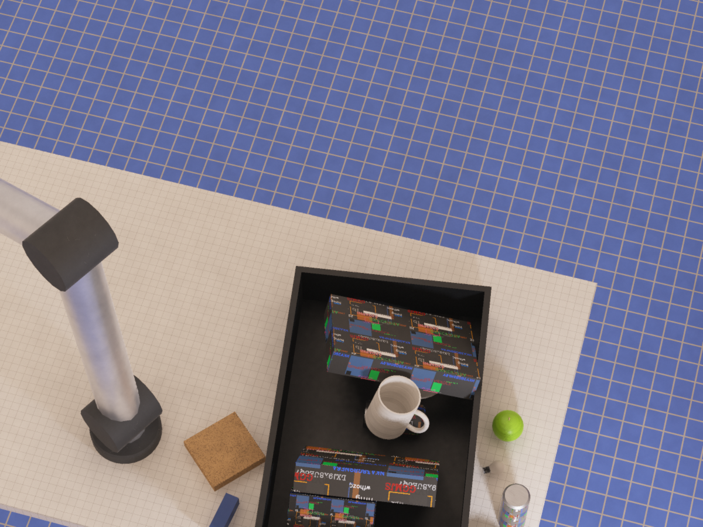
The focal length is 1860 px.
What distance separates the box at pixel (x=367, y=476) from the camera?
11.5ft
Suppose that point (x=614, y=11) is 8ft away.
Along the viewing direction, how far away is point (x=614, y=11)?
8ft
